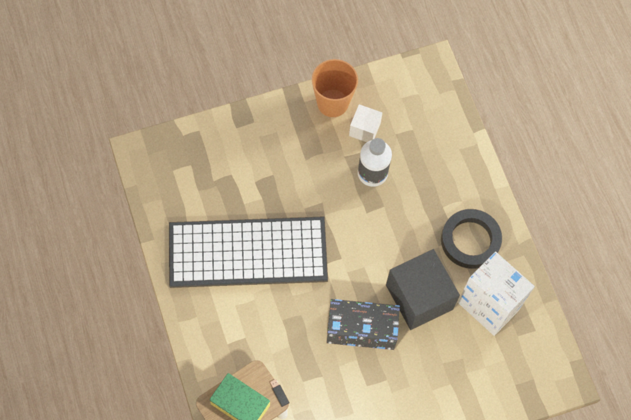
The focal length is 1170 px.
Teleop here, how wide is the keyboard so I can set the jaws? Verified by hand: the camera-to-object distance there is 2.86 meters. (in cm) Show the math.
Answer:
Distance ≈ 286.0 cm (your figure)
Edges: (246, 219), (248, 284)
Span in the image = √((248 - 246)² + (284 - 219)²) = 65 px
Actual span = distance · span in the image / focal length = 286.0 · 65 / 1170 = 15.9 cm
